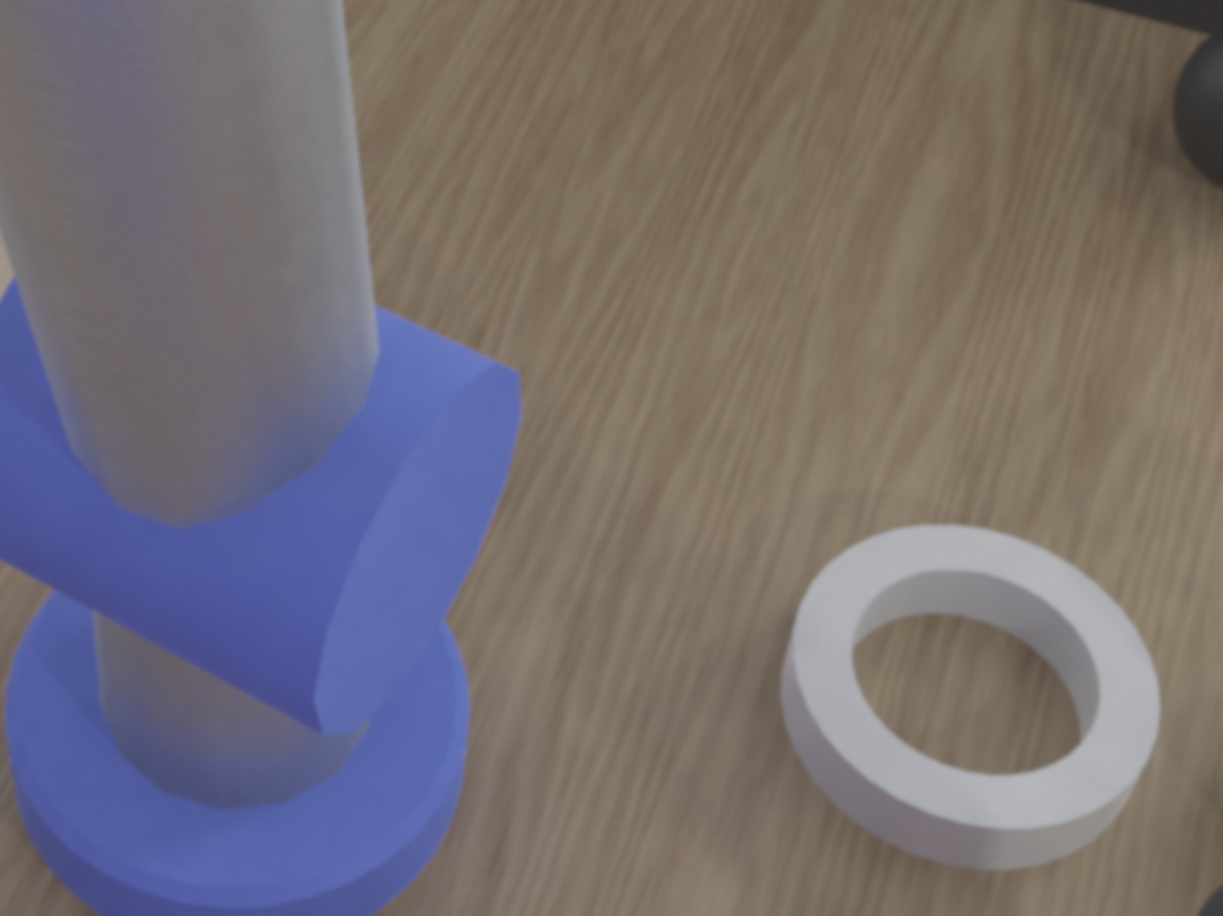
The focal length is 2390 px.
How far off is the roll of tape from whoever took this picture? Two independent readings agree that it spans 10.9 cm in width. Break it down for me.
Actual size = 10.9 cm (as stated)
Edges: (800, 612), (1135, 780)
Size in pixels = √((1135 - 800)² + (780 - 612)²) = 375 px
Distance = focal length × actual size / size in pixels = 2390 × 10.9 / 375 = 69.5 cm
